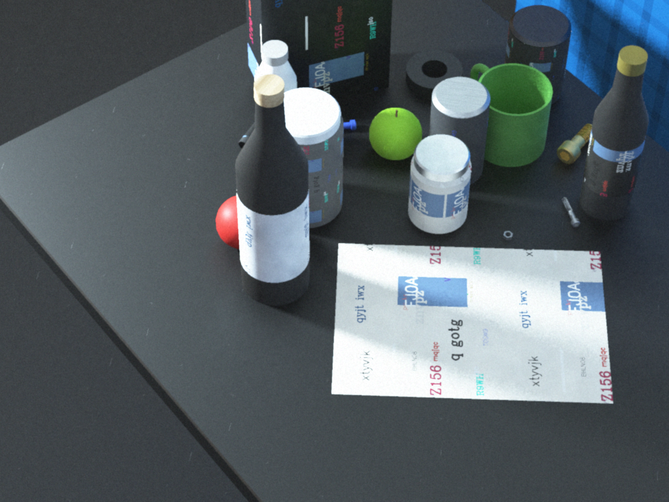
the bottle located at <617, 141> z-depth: 1.8 meters
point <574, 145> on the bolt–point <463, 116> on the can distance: 0.2 meters
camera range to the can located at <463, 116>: 1.9 meters
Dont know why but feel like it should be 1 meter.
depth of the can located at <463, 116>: 1.9 meters
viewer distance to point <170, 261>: 1.9 meters
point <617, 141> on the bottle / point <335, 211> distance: 0.3 meters
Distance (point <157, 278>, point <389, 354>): 0.3 meters
